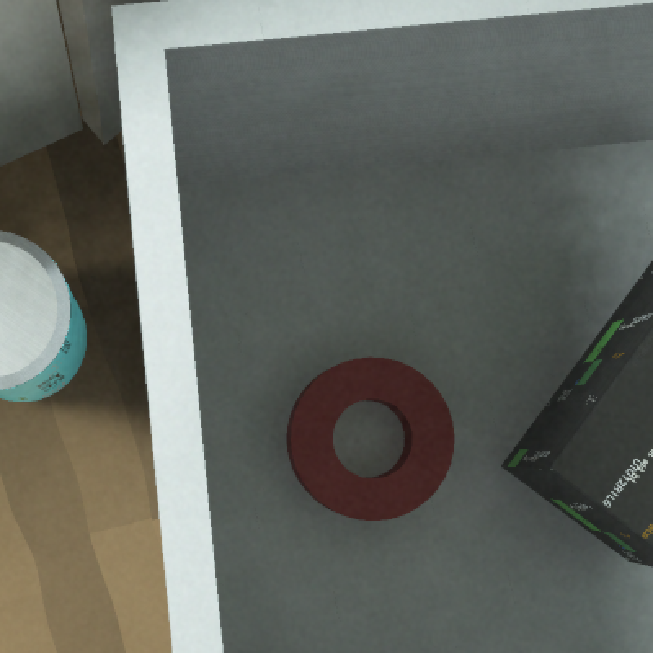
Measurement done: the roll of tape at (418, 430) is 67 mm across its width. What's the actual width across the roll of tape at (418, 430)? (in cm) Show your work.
True span ≈ 6.7 cm, as given
So the width is 6.7 cm.
